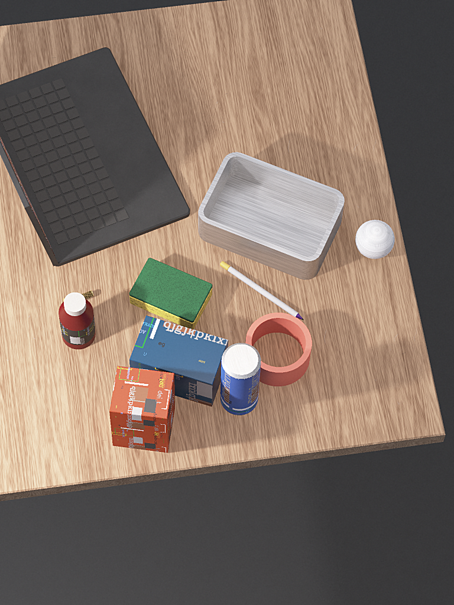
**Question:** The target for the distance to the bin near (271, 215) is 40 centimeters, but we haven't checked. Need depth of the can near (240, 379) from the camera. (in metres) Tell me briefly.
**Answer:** Measured from the camera, the can near (240, 379) is 2.53 m away.

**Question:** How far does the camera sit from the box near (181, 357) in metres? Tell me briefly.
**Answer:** The camera sees the box near (181, 357) at a depth of 2.6 m.

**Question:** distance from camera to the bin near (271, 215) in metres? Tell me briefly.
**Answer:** The depth of the bin near (271, 215) is 2.78 m.

